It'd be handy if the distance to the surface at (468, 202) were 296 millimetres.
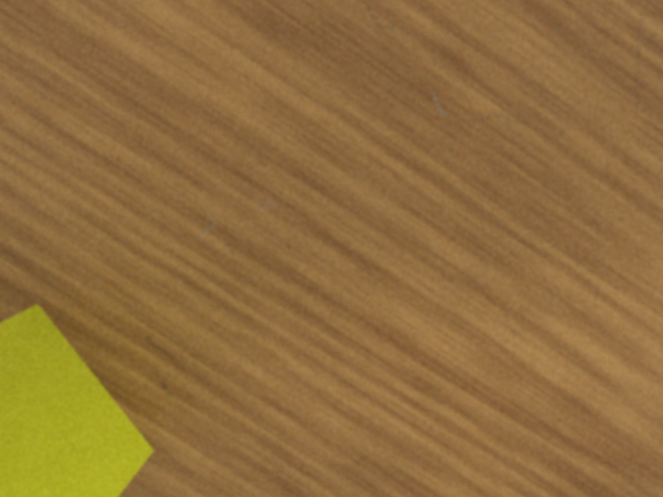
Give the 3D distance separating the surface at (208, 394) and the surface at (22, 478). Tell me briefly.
It's about 46 millimetres.

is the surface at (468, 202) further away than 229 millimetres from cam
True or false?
False.

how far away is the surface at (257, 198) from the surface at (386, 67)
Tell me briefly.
About 31 millimetres.

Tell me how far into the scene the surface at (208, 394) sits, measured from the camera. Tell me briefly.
Depth: 182 millimetres.

